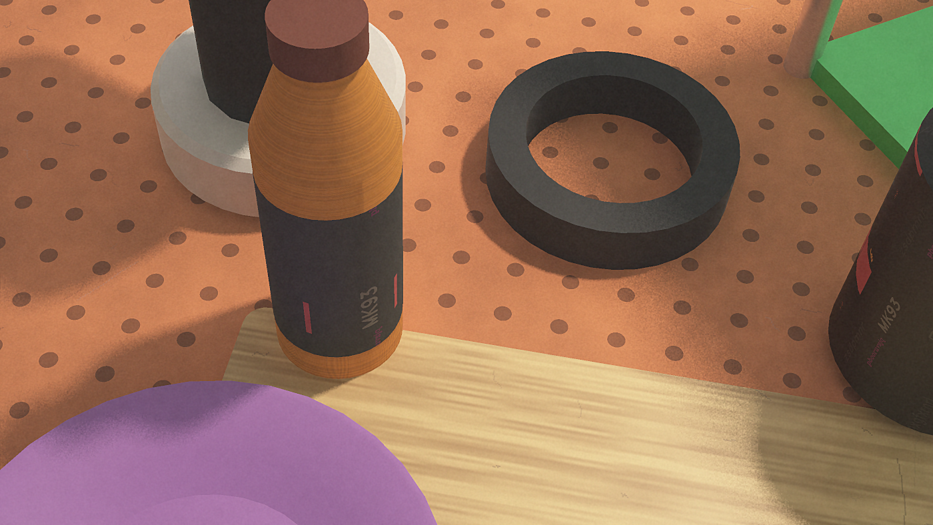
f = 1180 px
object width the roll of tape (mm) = 105
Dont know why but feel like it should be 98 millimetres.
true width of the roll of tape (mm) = 105
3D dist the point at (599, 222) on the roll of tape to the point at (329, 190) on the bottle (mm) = 145
